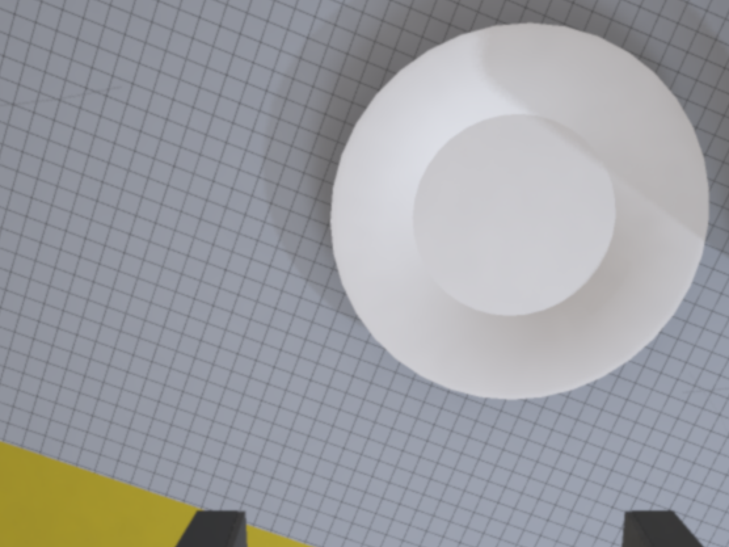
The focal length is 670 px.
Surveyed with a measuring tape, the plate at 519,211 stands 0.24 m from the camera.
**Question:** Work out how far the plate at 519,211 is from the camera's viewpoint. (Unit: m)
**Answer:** 0.24

